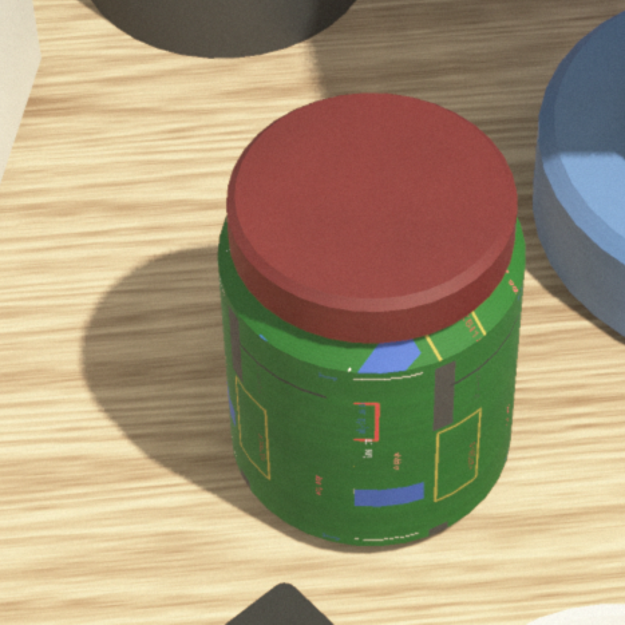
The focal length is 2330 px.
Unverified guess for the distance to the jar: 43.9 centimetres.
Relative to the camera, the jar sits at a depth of 49.8 centimetres.
